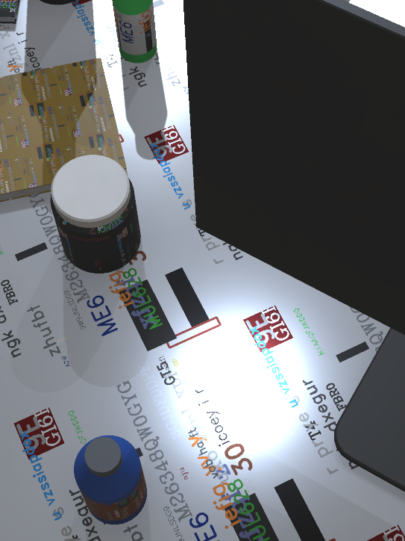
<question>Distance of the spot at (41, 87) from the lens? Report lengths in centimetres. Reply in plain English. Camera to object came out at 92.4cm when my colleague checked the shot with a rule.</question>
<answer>In camera coordinates, the spot at (41, 87) has a depth of 92.4cm.</answer>
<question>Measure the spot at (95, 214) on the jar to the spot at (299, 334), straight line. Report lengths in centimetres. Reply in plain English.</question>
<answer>A straight line from the spot at (95, 214) on the jar to the spot at (299, 334) would be 18.1cm long.</answer>
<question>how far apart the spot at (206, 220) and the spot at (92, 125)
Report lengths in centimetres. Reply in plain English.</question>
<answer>The straight-line distance between the spot at (206, 220) and the spot at (92, 125) is 21cm.</answer>
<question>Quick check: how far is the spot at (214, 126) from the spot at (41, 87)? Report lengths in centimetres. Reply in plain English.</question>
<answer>The Euclidean distance from the spot at (214, 126) to the spot at (41, 87) measures 33.5cm.</answer>
